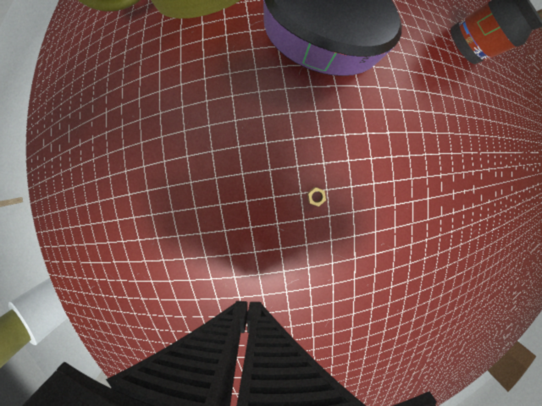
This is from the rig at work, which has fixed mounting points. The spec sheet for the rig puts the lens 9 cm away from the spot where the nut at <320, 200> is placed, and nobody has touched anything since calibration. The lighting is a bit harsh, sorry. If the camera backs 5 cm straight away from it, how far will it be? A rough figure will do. 14 cm.
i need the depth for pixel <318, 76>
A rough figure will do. 8 cm.
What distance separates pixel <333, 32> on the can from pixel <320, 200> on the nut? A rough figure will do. 7 cm.
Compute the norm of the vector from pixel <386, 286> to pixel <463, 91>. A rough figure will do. 14 cm.
